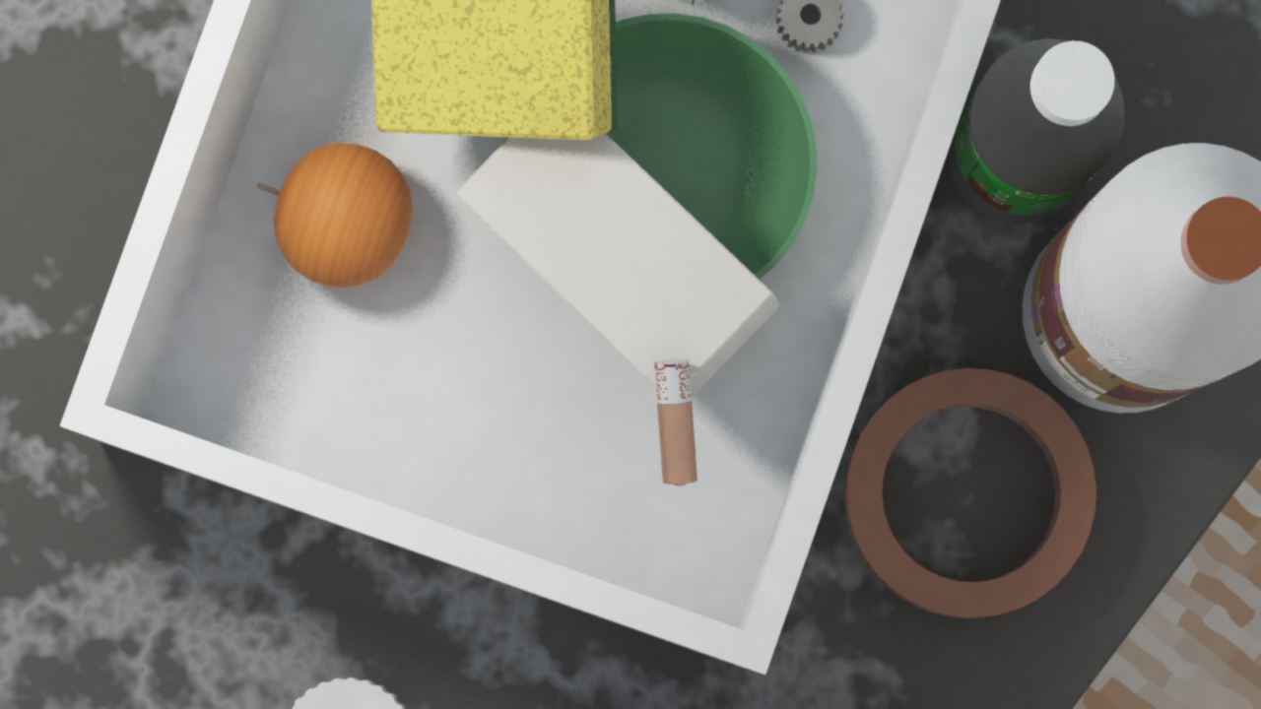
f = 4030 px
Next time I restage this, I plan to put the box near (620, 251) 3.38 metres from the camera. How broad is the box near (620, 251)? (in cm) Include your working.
Depth: about 166.1 cm
Edge pixels: (566, 302), (670, 195)
Size in the image = sqrt((670 - 566)^2 + (302 - 195)^2) = 149 px
True size = depth * size in the image / focal length = 166.1 * 149 / 4030 = 6.1 cm
